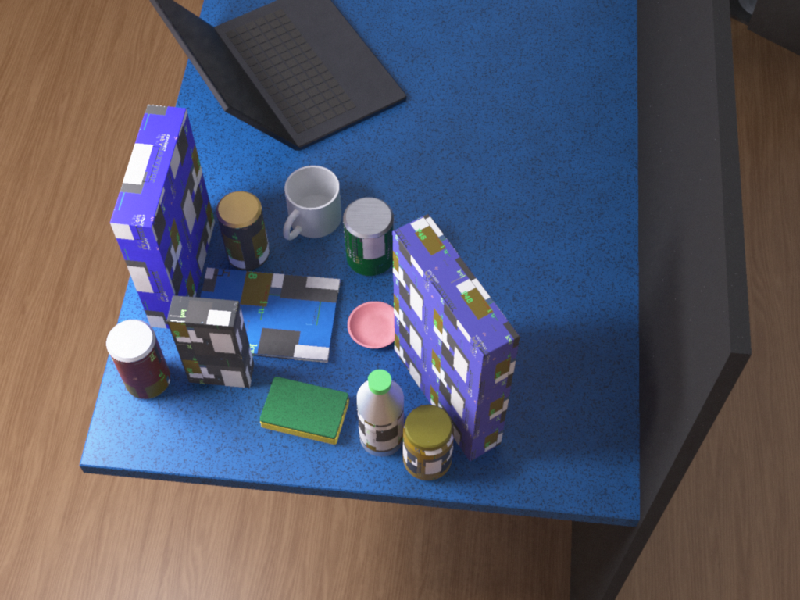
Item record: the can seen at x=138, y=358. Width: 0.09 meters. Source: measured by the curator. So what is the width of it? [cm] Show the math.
Actual span = 9.0 cm, as given
No estimate is needed, so the answer is 9.0 cm.
